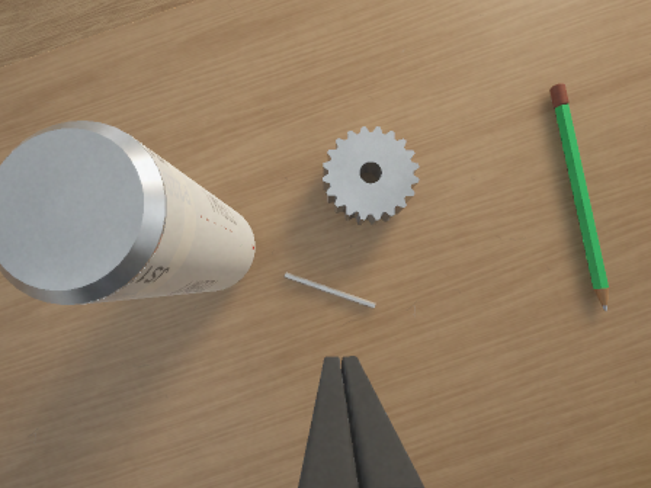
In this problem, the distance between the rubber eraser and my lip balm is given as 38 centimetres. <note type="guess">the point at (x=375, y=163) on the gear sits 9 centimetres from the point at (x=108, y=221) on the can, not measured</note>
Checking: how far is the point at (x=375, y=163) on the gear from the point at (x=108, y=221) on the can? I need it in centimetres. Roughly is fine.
15
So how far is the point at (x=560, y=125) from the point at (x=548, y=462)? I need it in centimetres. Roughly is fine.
20
